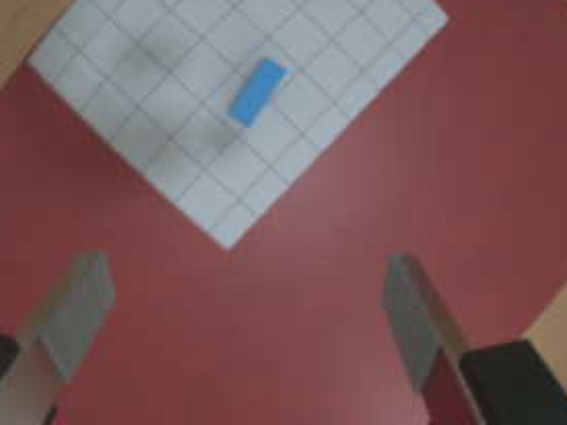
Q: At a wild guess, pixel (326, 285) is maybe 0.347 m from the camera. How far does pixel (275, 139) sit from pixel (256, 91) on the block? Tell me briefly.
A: Looks like 0.054 m.
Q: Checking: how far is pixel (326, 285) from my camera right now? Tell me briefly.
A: Close to 0.398 m.
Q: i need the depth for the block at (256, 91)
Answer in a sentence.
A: I'd say 0.313 m.
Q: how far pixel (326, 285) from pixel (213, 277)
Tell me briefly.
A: ~0.129 m
